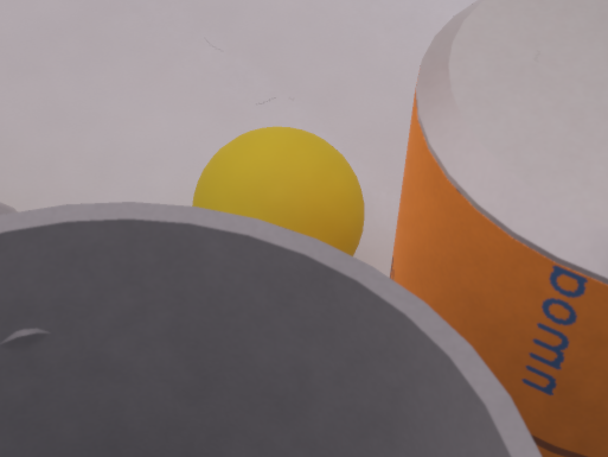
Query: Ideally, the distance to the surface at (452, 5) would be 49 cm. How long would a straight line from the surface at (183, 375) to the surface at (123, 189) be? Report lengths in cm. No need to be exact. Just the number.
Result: 15
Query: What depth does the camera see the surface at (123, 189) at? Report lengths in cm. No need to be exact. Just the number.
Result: 31
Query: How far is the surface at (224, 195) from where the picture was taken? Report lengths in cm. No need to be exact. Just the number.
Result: 26
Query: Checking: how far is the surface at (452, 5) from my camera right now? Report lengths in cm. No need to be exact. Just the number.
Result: 38
